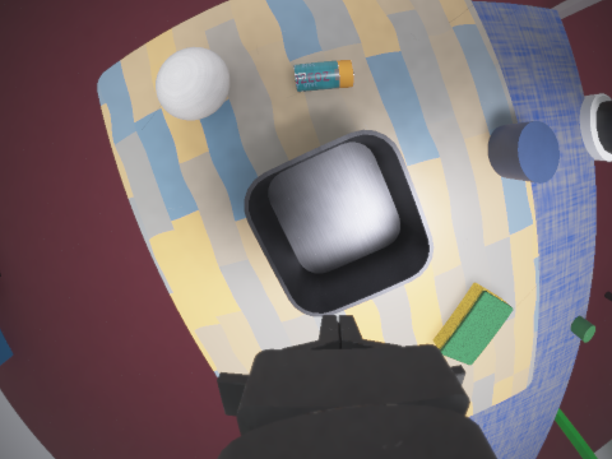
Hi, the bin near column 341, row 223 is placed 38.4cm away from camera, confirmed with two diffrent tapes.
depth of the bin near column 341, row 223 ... 38.4cm
